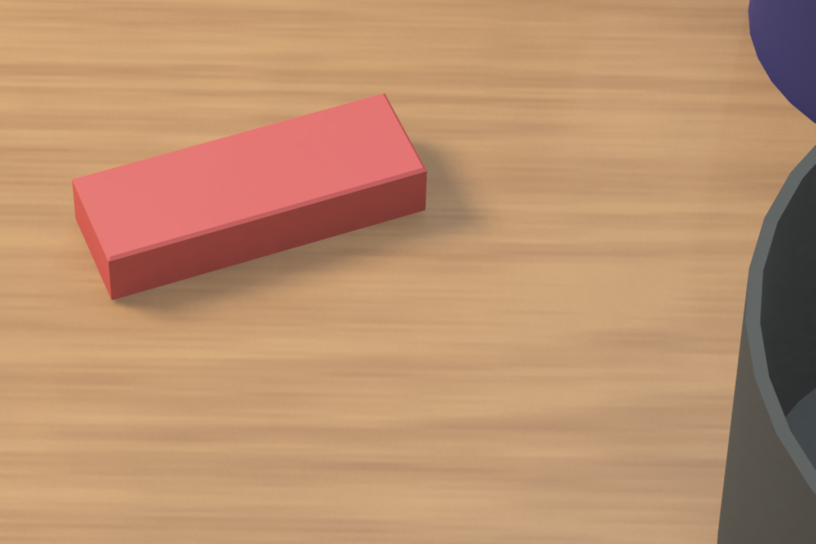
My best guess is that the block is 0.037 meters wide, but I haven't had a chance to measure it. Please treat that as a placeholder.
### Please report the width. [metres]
0.032

